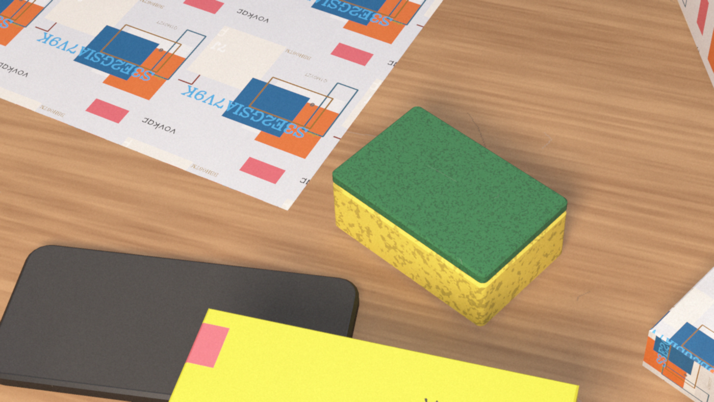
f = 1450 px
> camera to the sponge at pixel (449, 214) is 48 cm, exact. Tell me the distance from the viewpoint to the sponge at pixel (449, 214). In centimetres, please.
48
